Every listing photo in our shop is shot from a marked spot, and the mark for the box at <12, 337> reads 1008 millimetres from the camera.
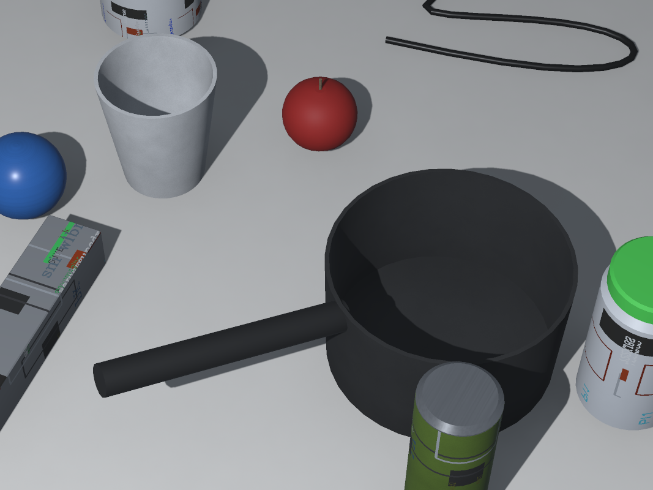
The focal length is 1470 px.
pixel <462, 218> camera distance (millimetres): 1073
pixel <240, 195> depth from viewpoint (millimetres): 1148
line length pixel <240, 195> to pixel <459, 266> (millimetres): 182
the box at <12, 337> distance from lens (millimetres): 1008
